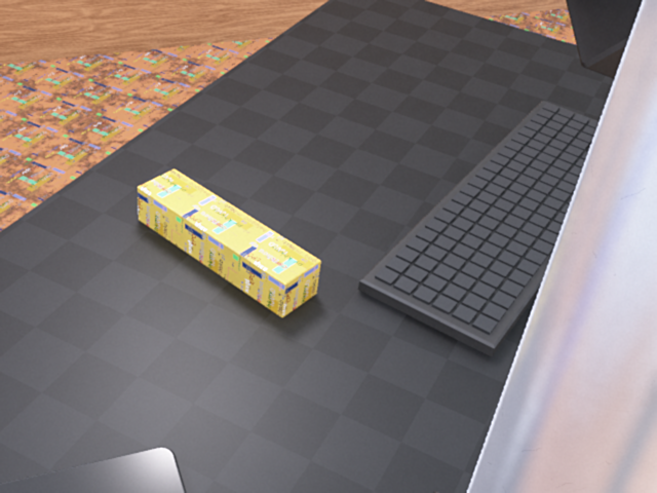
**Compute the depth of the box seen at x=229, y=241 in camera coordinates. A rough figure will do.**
29 inches

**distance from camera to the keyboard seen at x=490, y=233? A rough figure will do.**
32 inches

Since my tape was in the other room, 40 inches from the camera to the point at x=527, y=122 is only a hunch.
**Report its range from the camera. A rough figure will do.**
39 inches

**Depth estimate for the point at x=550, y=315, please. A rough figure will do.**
11 inches

